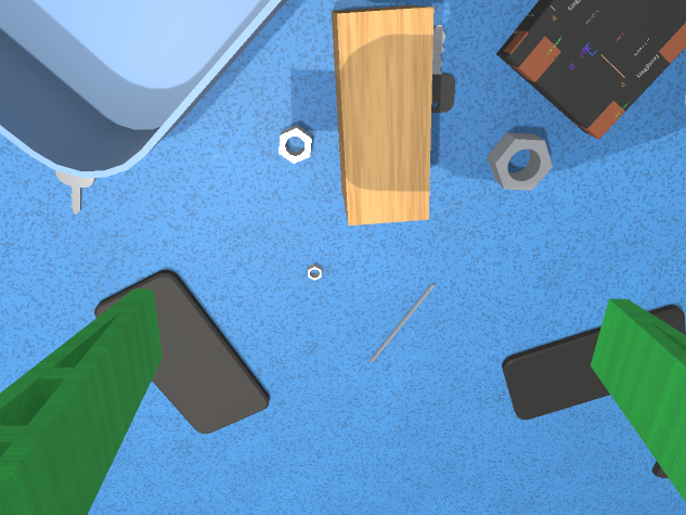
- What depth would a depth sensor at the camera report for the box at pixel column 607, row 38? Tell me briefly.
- 29.2 centimetres.
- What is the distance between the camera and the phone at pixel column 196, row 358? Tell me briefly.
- Maybe 38.5 centimetres.
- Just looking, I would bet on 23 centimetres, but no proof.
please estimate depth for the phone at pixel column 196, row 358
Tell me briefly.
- Depth: 38.5 centimetres.
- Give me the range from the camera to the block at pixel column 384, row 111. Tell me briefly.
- Depth: 26.1 centimetres.
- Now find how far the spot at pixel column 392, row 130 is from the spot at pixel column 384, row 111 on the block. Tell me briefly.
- Roughly 1.1 centimetres.
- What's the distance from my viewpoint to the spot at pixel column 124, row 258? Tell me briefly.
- Approximately 35.4 centimetres.
